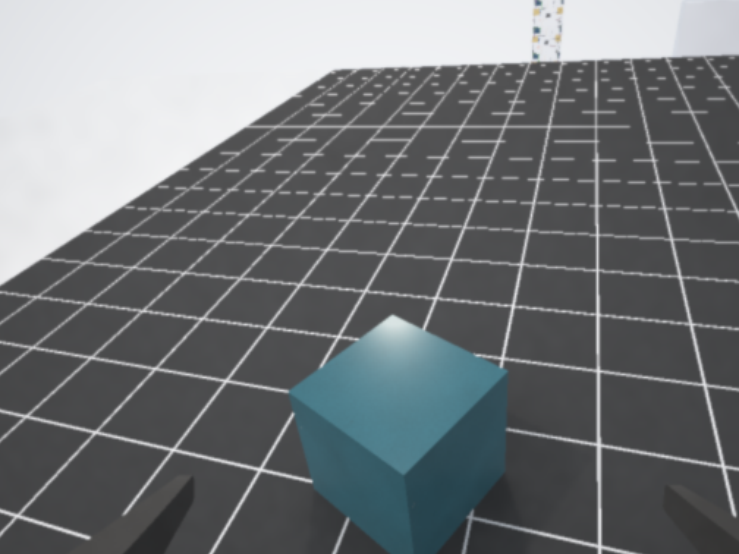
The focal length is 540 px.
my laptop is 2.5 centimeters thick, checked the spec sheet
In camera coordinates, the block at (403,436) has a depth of 14.2 centimeters.
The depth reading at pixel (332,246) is 32.8 centimeters.
